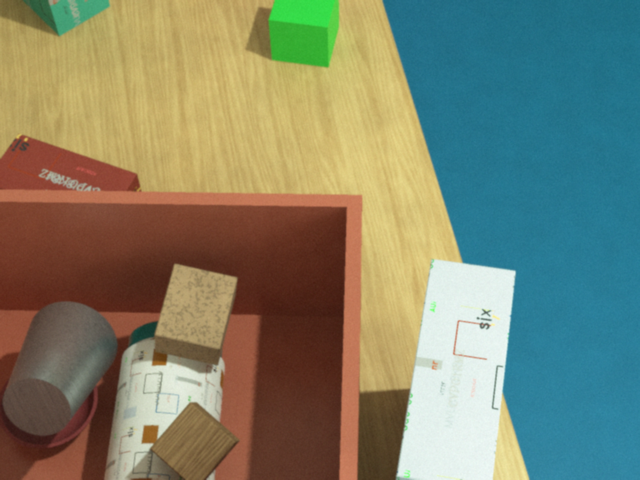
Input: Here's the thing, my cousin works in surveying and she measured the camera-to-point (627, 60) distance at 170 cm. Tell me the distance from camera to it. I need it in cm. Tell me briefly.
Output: The camera is separated from point (627, 60) by 170 cm.
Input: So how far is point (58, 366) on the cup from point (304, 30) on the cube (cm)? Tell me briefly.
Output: From point (58, 366) on the cup to point (304, 30) on the cube it is 35.7 cm.
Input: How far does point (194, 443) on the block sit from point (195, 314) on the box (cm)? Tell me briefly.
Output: From point (195, 314) on the box to point (194, 443) on the block it is 8.7 cm.
